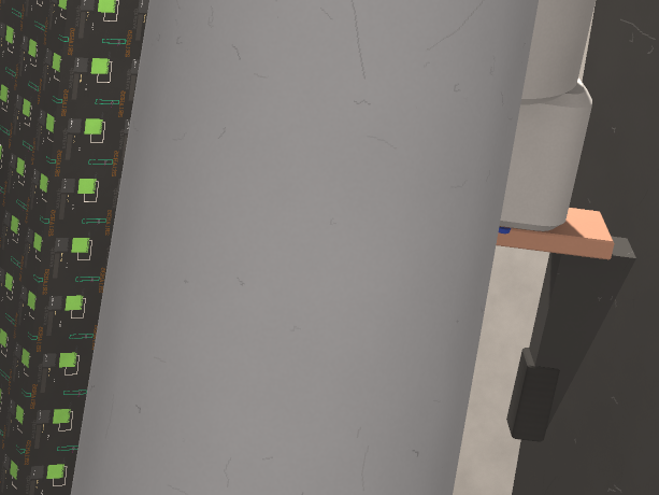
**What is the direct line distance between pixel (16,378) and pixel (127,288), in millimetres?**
1935 mm

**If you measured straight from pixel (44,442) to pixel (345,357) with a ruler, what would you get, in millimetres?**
1960 mm

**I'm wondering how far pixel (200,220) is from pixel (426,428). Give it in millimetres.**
55 mm

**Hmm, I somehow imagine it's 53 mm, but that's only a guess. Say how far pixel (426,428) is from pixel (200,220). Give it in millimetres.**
55 mm

